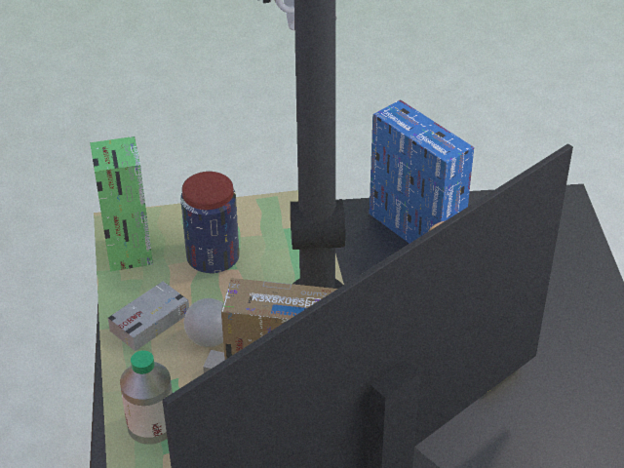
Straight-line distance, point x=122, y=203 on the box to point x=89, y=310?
1.4 m.
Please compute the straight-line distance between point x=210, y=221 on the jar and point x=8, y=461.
1.25 m.
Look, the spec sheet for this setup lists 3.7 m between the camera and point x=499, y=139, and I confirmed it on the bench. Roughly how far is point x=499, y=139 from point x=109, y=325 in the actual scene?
2.13 m.
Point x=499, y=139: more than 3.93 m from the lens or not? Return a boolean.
False
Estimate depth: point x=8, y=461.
2.81 m.
